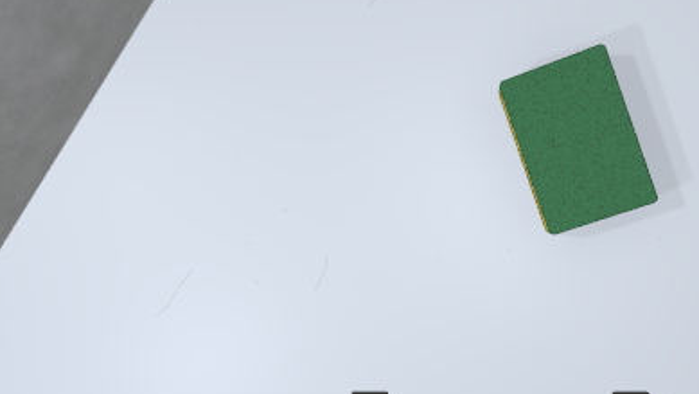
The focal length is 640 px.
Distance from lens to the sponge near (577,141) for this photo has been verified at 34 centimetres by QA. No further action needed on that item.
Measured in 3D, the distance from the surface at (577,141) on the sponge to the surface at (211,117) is 21.8 centimetres.
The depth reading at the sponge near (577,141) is 34 centimetres.
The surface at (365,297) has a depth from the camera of 38.6 centimetres.
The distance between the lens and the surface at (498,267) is 37.1 centimetres.
